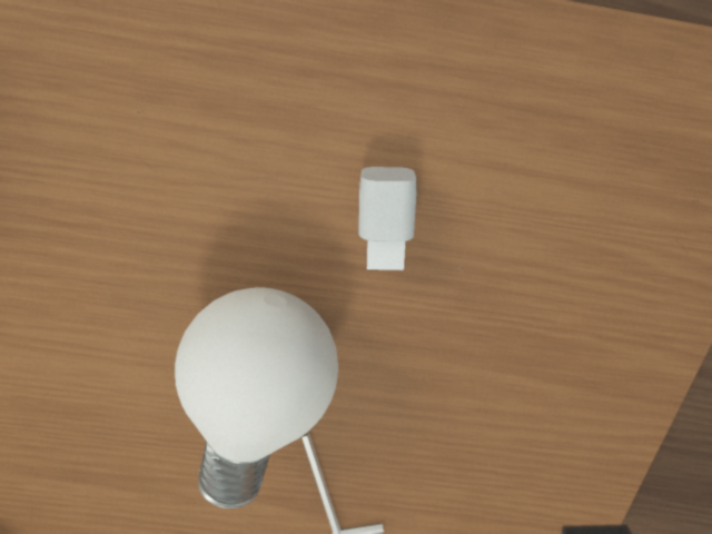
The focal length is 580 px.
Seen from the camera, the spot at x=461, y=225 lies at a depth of 219 mm.
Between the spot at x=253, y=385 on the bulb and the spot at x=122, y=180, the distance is 91 mm.
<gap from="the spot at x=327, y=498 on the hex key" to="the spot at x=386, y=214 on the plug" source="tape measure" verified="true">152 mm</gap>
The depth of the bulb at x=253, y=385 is 183 mm.
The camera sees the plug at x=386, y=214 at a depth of 198 mm.
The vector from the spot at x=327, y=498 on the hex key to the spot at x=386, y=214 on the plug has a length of 152 mm.
